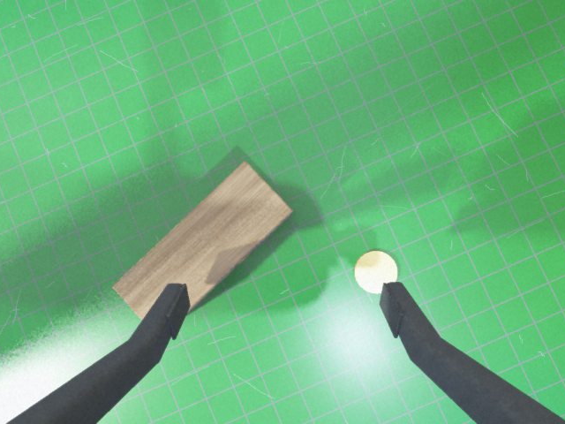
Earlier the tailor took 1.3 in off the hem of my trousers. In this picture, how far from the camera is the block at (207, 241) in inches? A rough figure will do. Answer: 5 in.
